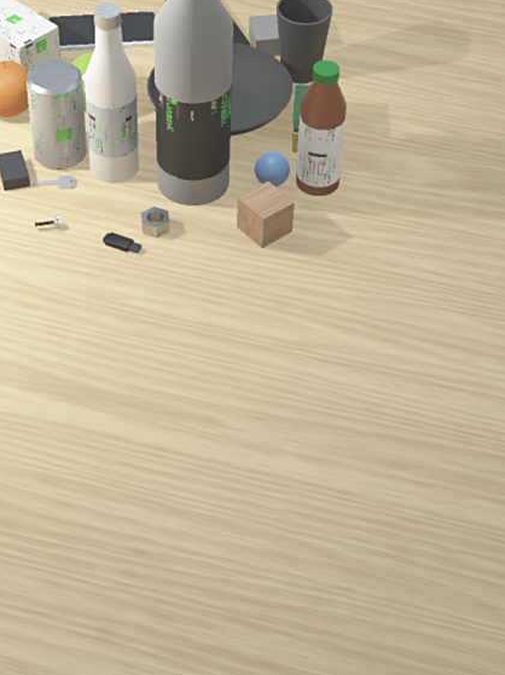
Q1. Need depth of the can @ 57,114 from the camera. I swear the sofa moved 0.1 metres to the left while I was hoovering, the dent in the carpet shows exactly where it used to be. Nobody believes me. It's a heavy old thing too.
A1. 1.75 metres.

